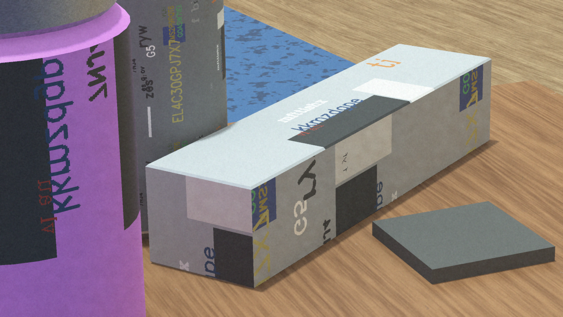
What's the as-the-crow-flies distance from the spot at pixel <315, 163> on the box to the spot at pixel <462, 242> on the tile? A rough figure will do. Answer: Roughly 6 centimetres.
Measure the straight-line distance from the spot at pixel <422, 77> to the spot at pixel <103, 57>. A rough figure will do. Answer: I get 27 centimetres.
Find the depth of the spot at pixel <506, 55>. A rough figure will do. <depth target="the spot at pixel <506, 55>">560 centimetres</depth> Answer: Depth: 560 centimetres.
